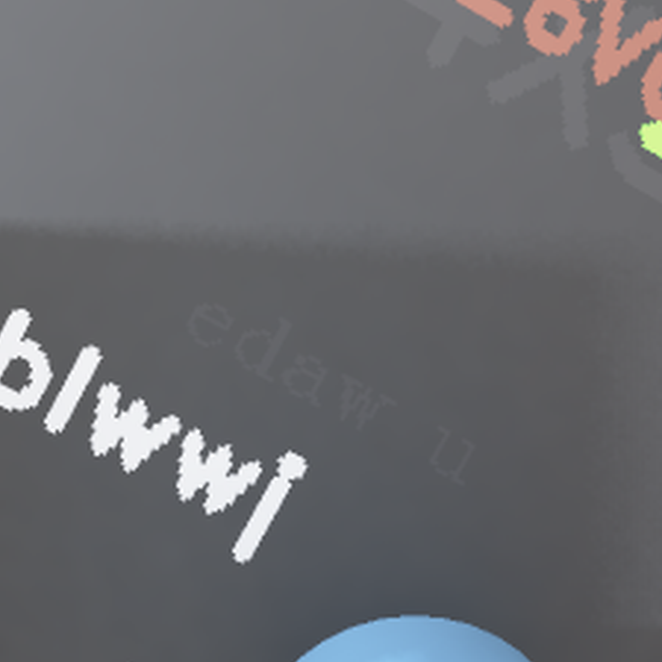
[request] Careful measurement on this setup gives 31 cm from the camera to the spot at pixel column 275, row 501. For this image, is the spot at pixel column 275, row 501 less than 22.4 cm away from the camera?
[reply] no
